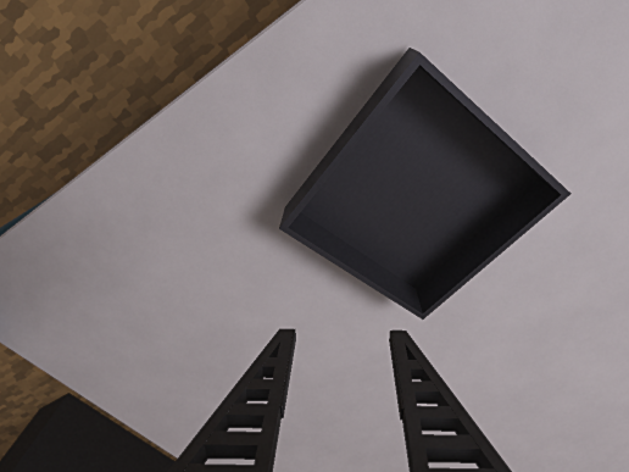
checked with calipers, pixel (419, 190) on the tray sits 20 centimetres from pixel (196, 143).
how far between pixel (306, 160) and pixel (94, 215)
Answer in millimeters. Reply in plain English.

The distance from pixel (306, 160) to pixel (94, 215) is 211mm.

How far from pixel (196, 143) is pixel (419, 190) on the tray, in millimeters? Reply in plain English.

Taking depth into account, pixel (419, 190) on the tray and pixel (196, 143) are 200mm apart.

